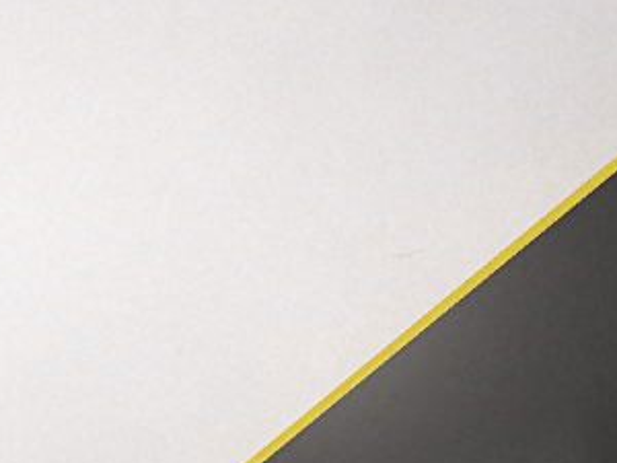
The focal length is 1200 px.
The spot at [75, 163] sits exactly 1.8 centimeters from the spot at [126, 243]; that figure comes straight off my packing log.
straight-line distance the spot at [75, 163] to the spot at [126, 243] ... 1.8 centimeters.
